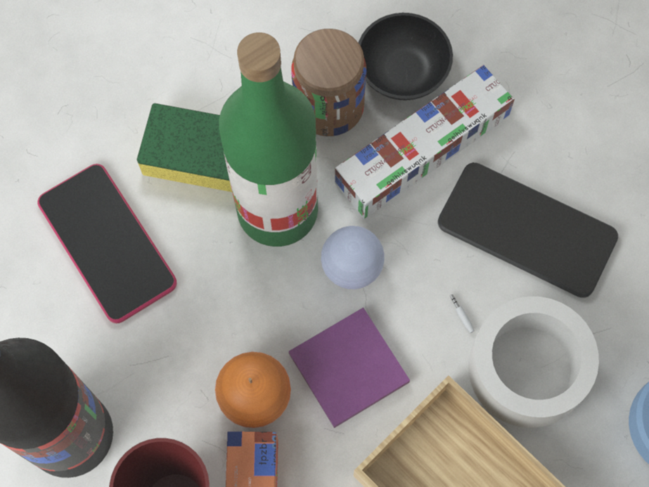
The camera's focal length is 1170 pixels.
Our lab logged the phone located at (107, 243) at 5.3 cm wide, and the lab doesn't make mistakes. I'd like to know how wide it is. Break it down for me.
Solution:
Actual size ≈ 5.3 cm, as given
Answer: 5.3 cm
